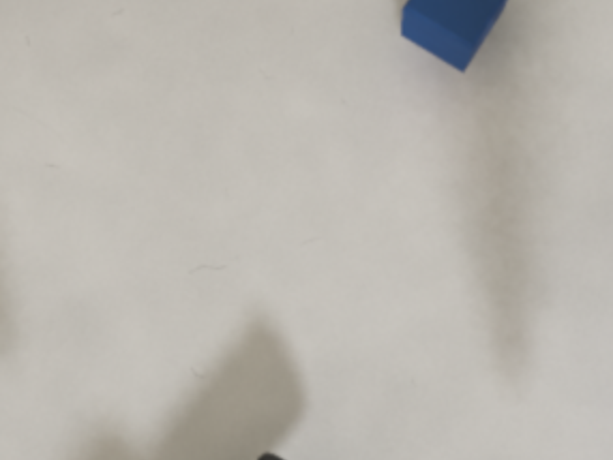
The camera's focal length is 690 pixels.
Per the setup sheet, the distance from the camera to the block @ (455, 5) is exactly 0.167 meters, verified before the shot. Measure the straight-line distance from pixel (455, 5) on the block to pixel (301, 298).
0.084 meters
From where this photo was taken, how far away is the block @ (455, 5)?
0.167 meters
